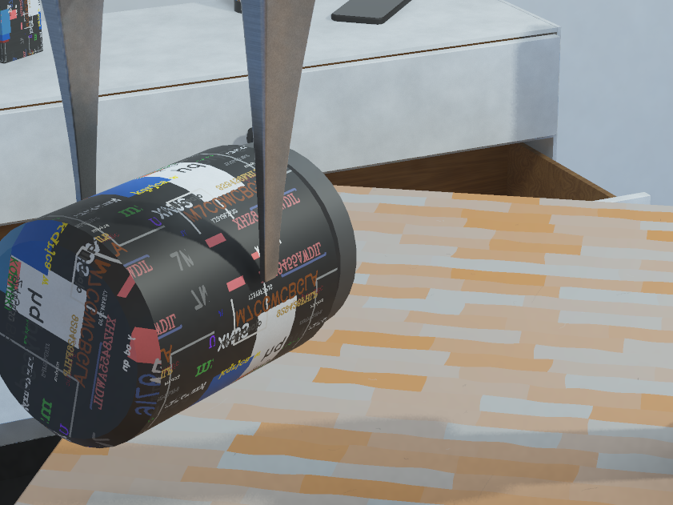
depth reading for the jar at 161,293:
69 centimetres
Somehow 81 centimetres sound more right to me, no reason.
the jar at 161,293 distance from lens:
69 centimetres
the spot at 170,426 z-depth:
92 centimetres
